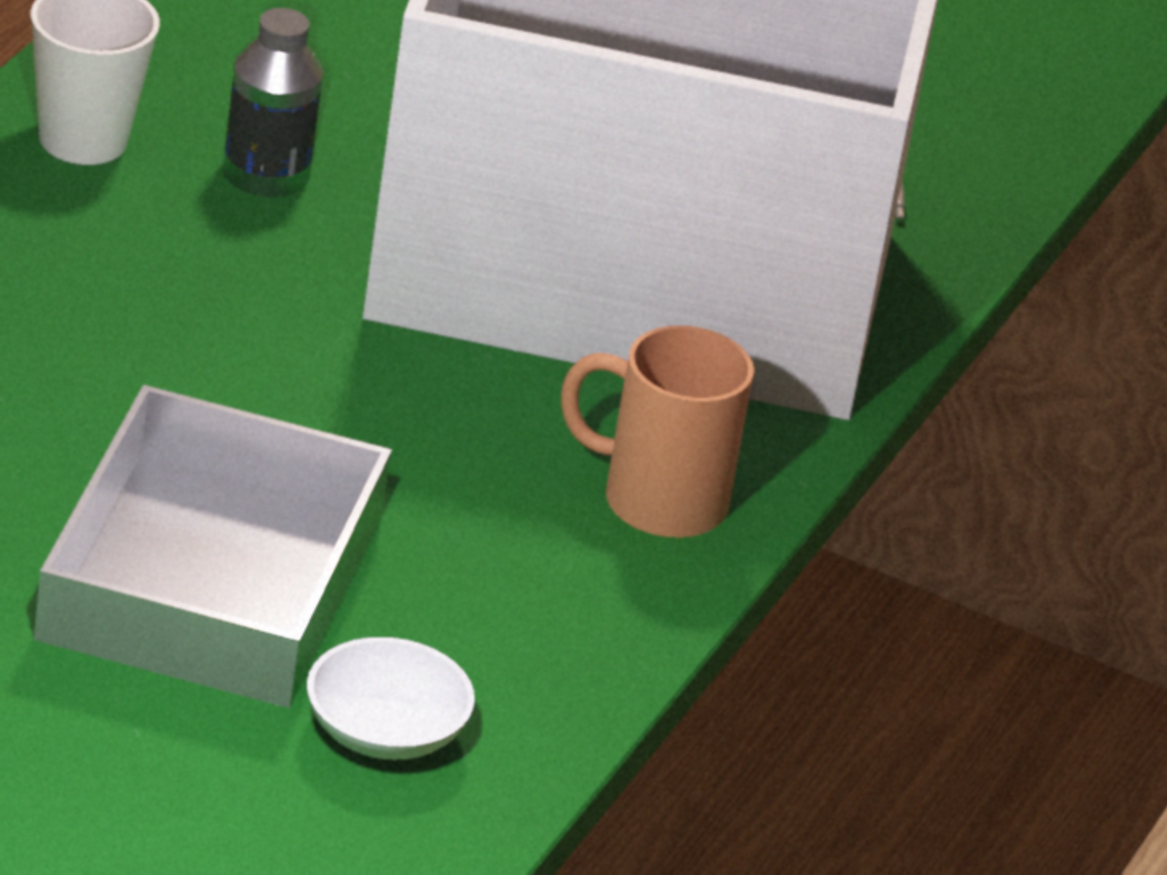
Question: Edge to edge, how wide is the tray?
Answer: Maybe 0.16m.

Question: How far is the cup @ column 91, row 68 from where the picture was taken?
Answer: That's 3.69m.

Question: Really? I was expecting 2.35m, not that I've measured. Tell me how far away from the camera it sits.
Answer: Around 3.69m.

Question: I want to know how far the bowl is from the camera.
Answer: Approximately 3.37m.

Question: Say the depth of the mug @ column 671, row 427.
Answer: 3.48m from the camera.

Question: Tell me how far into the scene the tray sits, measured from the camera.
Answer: About 3.45m from the camera.

